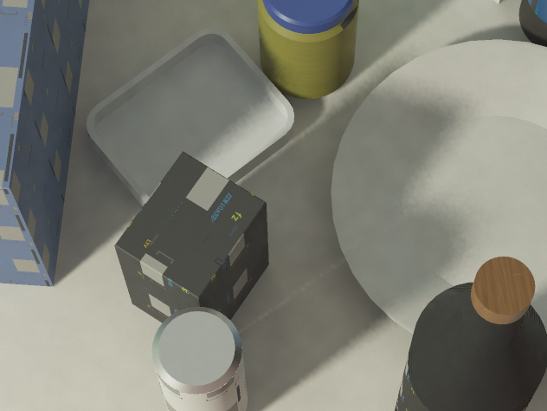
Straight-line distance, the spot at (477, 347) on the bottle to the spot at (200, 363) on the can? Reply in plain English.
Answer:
That's roughly 18.4 cm.
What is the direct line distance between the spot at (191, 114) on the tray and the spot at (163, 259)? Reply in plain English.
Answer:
It comes to 18.9 cm.
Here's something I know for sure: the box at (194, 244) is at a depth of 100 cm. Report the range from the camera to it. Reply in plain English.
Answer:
That's 100 cm.
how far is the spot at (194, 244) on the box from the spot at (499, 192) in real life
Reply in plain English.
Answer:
It comes to 23.9 cm.
